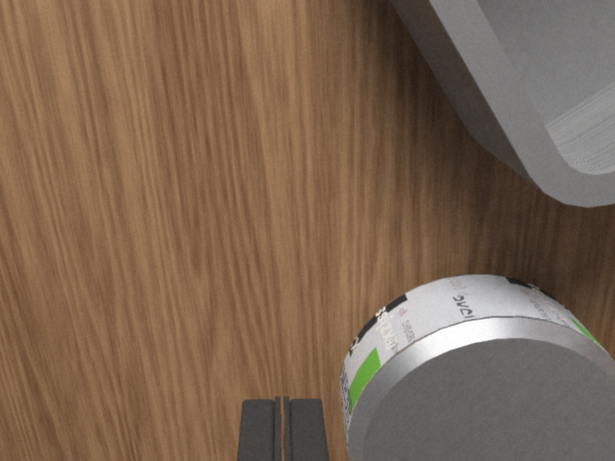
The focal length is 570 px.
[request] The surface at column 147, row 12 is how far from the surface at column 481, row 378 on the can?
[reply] 14 cm
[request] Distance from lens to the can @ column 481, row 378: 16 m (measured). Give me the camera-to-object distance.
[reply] About 16 cm, going by the photo. Is 16 m a typo?
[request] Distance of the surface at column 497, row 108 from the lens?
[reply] 12 cm
